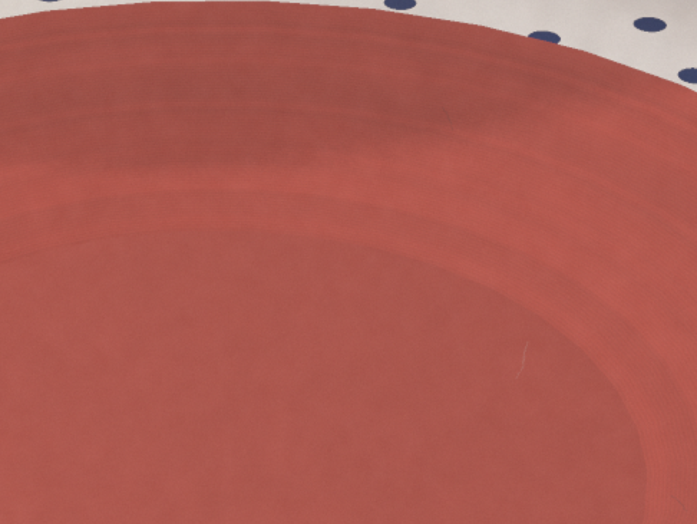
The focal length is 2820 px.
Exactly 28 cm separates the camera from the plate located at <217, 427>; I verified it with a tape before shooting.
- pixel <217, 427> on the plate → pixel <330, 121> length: 5.3 cm
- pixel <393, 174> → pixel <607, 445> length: 5 cm
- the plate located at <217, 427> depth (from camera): 28 cm
